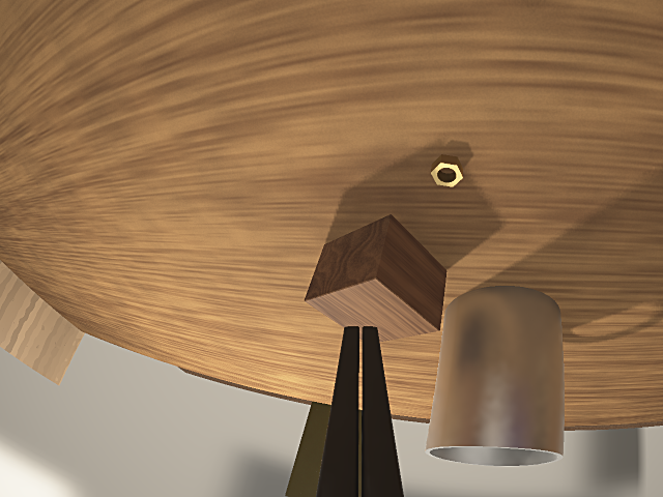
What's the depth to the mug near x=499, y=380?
around 177 mm
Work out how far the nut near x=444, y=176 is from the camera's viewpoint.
around 161 mm
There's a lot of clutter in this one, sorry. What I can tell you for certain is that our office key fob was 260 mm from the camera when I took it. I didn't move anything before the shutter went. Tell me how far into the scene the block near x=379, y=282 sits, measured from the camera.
around 171 mm
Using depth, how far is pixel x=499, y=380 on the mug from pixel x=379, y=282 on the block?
around 90 mm
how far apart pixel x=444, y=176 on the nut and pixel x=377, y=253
around 50 mm
